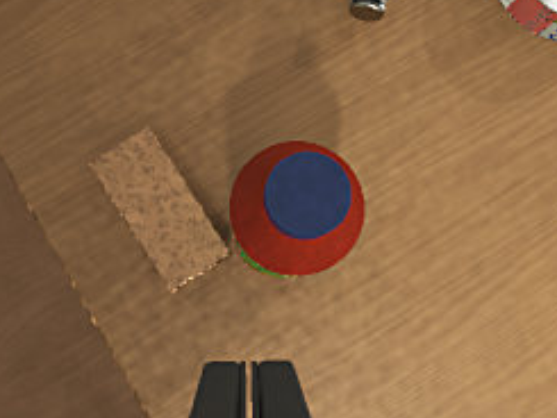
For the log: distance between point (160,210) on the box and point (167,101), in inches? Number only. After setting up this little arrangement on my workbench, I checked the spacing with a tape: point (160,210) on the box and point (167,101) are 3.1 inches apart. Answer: 3.1
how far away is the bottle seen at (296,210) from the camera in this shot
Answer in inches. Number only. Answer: 9.6
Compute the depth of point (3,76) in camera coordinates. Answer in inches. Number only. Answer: 15.3
